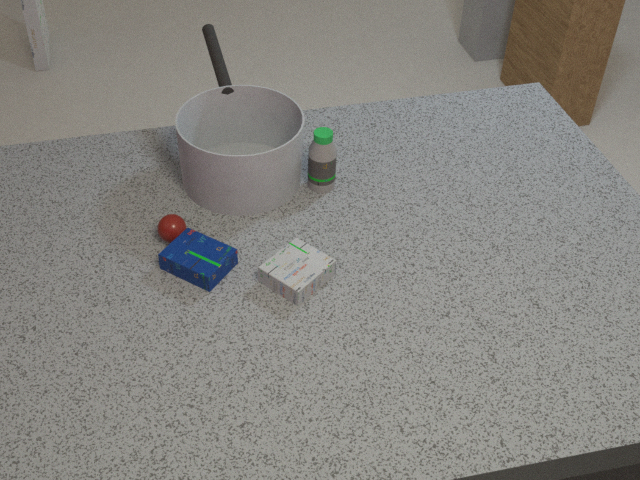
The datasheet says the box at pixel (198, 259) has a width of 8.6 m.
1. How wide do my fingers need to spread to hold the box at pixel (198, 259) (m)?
Roughly 0.094 m. The 8.6 m figure must have the wrong number or unit.
